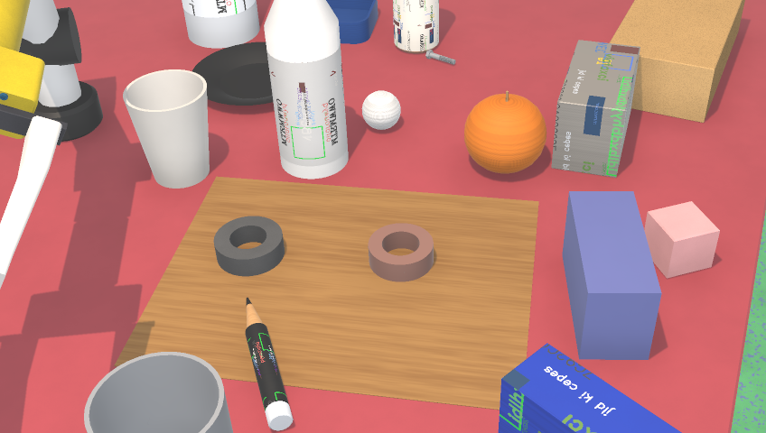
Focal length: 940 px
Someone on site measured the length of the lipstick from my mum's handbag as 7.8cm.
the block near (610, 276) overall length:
13.8cm
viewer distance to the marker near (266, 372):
68.5cm
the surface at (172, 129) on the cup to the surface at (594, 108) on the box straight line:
38.4cm
